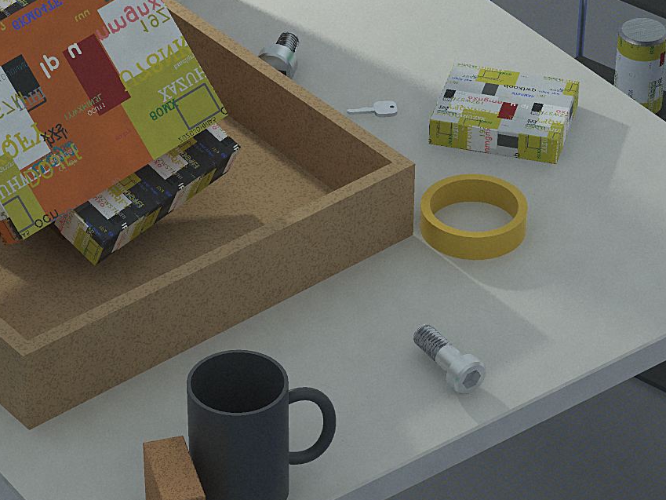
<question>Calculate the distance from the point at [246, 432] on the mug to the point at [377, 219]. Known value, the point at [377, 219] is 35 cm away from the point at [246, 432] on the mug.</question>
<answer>35 cm</answer>
